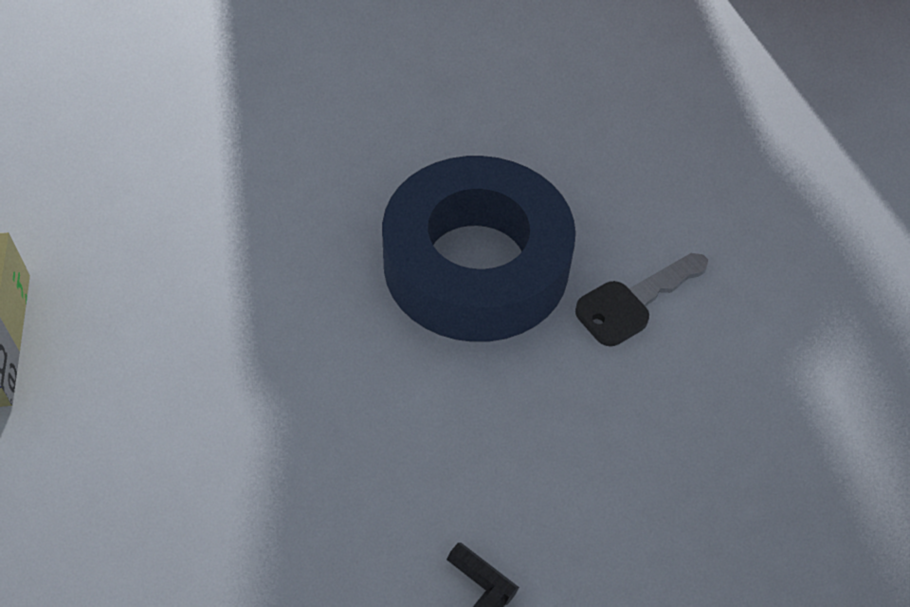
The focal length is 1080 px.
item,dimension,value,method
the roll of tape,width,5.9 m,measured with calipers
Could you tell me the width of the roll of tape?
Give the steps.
5.9 m can't be right, so I'll go by the picture.
Depth ≈ 33.2 cm
Opposite edges: (383, 248), (573, 248)
Span in the image = 573 − 383 = 190 px
Real span = depth × span in the image / focal length = 33.2 × 190 / 1080 = 5.8 cm
